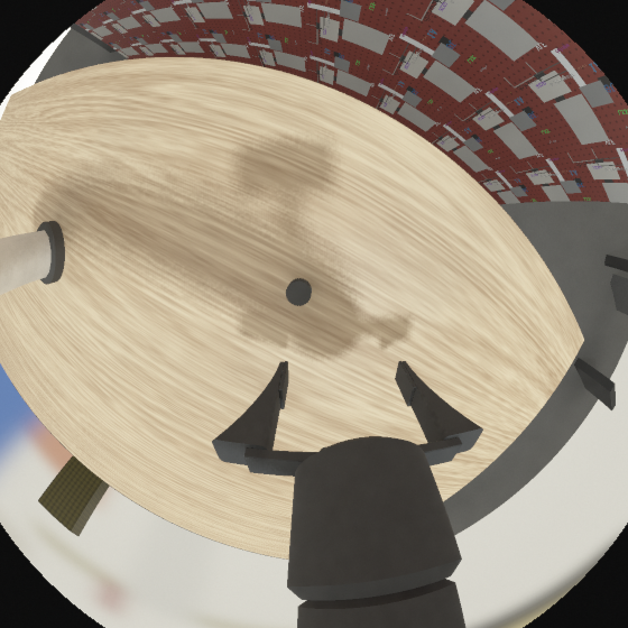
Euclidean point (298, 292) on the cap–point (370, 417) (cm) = 16
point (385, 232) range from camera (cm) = 17.6
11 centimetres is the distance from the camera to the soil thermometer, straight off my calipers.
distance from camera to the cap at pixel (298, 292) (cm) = 17.9
